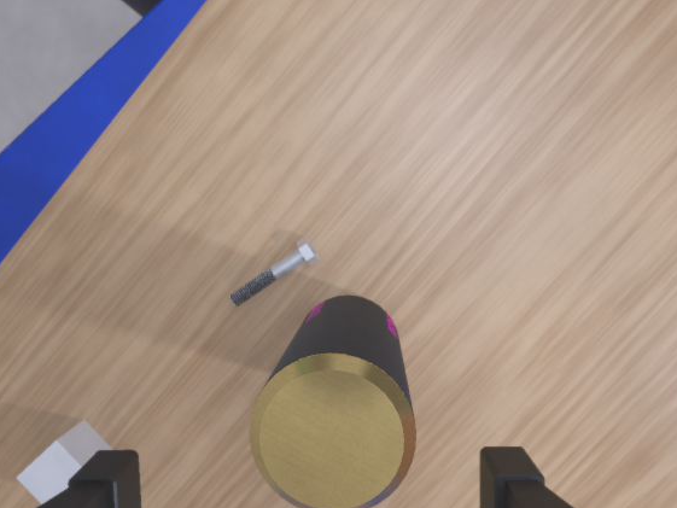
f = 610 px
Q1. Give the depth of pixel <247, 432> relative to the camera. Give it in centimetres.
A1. 32.9

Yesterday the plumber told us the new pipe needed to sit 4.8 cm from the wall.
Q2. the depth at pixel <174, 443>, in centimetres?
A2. 33.2

